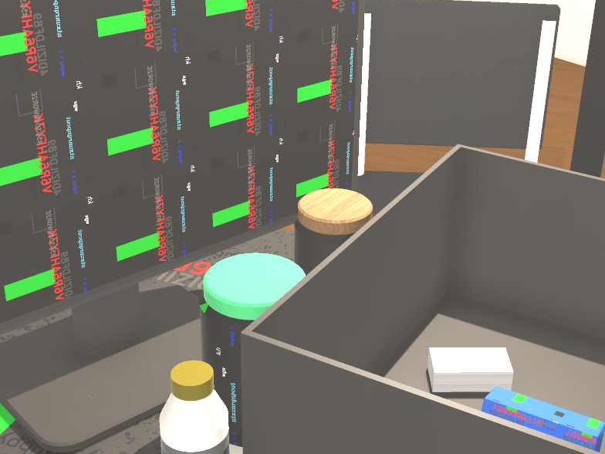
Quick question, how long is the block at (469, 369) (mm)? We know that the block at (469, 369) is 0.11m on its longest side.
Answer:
110 mm.
